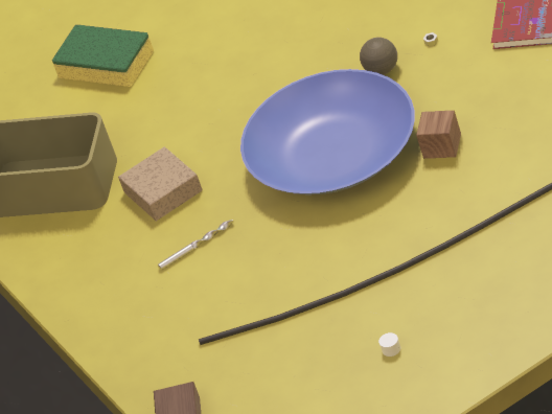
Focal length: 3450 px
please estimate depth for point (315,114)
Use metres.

3.56

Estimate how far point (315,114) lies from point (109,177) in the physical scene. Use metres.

0.22

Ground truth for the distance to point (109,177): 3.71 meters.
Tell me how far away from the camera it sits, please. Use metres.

3.71

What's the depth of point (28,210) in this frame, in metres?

3.71

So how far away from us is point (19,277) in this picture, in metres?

3.65

